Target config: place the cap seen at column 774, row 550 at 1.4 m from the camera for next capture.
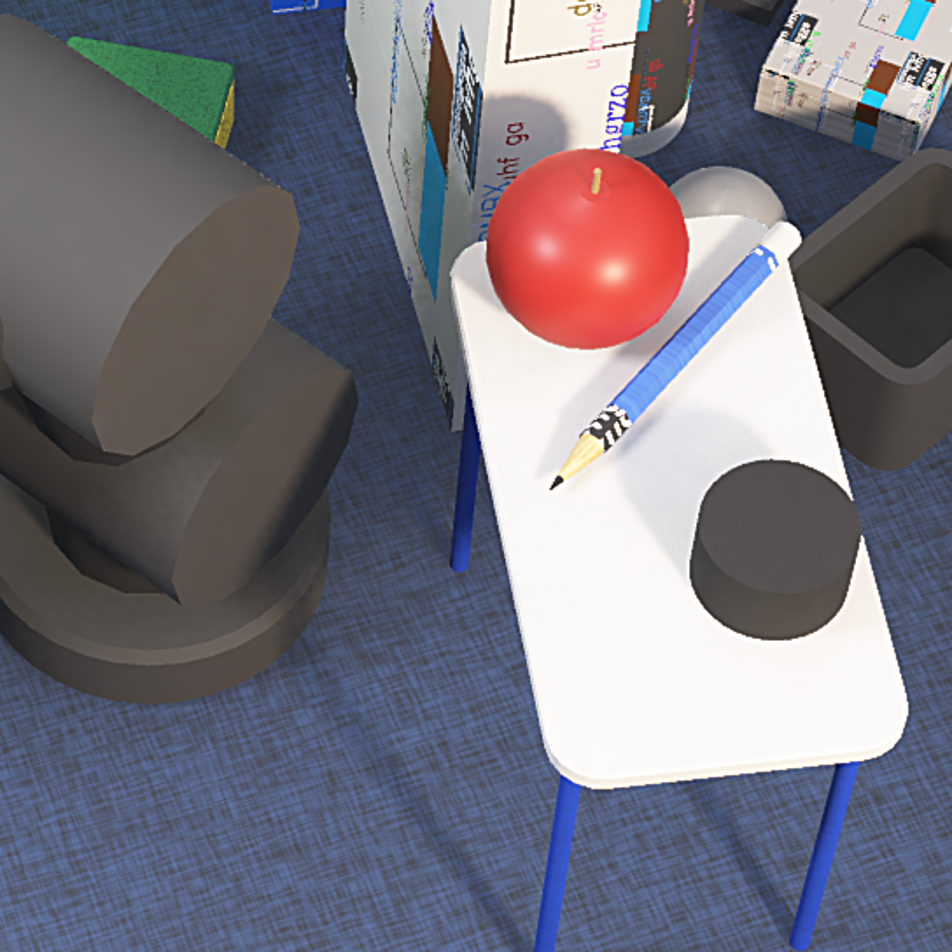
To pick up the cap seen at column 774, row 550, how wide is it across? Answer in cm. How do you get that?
Distance from the camera ~ 123.5 cm
Edge pixels: (696, 534), (852, 565)
Span in the image = sqrt((852 - 696)**2 + (565 - 534)**2) = 159 px
Focal length ~ 3900 px
Physical span = distance from the camera * span in the image / focal length = 123.5 * 159 / 3900 = 5.0 cm
